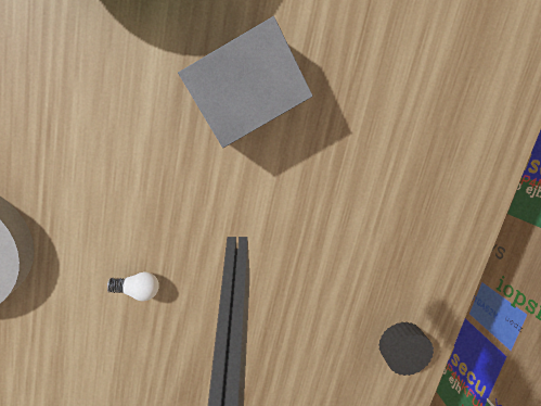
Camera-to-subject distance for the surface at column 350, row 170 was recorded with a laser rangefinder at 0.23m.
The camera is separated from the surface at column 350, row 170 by 0.23m.
